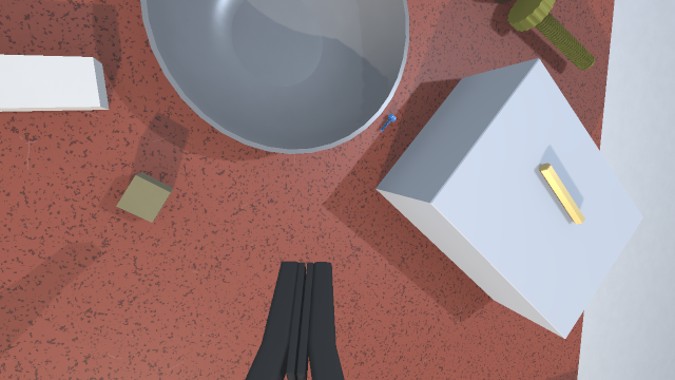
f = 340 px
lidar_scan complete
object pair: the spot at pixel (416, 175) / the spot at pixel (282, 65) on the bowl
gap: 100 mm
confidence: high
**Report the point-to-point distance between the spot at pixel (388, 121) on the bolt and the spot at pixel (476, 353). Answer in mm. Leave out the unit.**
204

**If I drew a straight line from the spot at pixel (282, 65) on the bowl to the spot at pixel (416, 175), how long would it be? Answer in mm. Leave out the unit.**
100

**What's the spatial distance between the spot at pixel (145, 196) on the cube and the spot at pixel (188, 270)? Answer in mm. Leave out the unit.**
52

